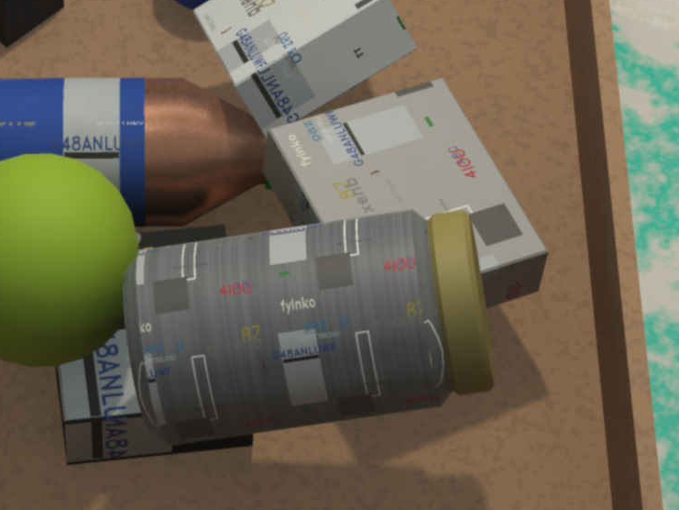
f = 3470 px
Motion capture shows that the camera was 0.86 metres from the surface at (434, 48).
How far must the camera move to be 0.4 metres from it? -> 0.46 metres
